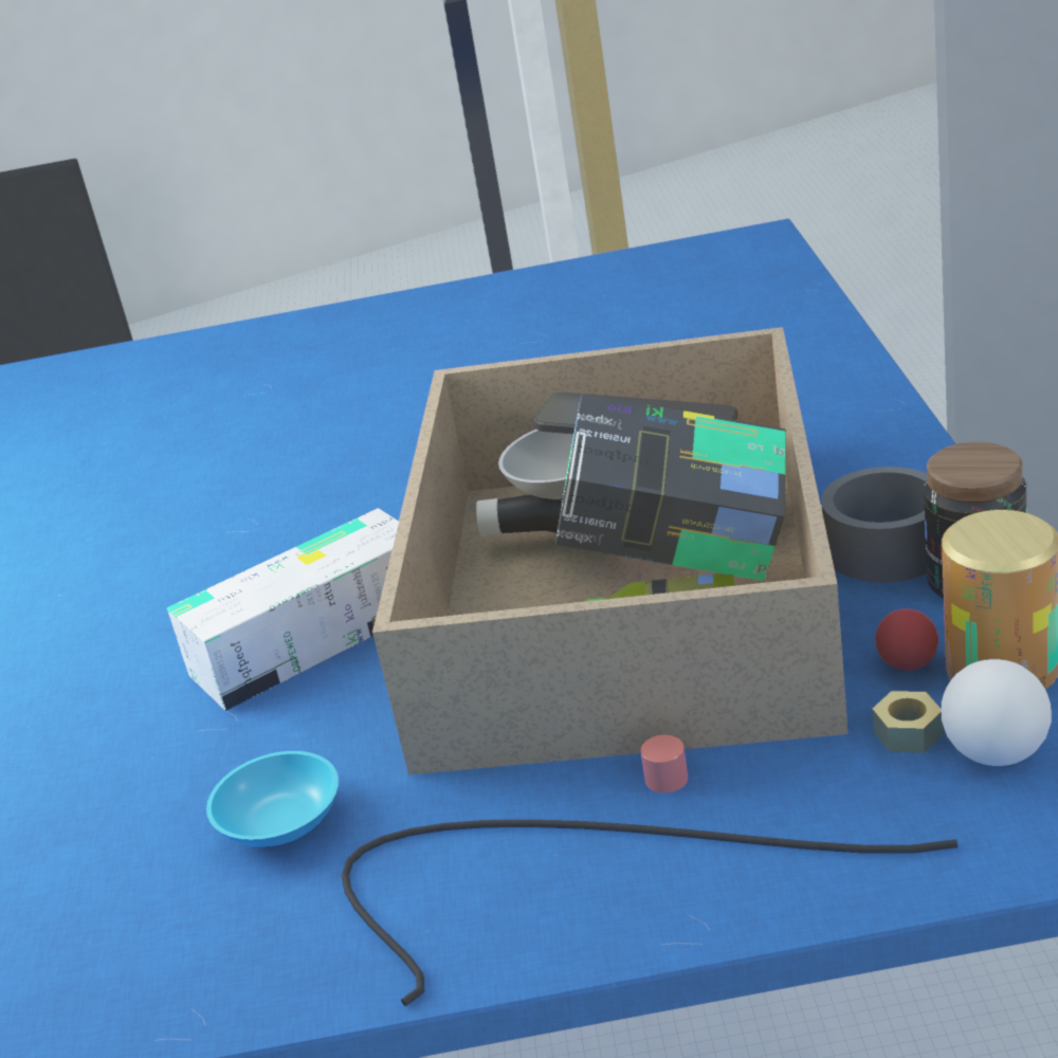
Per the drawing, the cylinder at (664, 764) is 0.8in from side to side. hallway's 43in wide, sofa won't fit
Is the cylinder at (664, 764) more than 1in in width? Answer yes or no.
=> no
